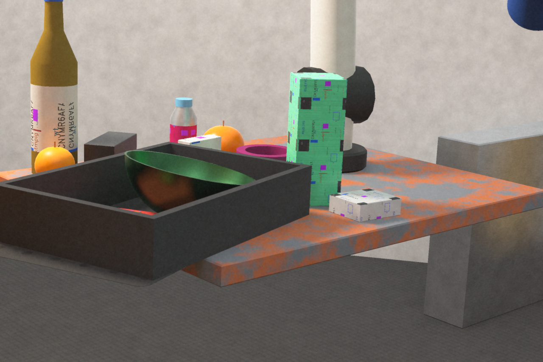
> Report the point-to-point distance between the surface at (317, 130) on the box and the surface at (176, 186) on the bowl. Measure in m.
~0.28 m
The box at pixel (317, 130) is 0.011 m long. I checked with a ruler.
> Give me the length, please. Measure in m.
That 0.011 m doesn't fit this picture. I'd estimate 0.2 m.
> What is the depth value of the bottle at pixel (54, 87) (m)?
~1.63 m
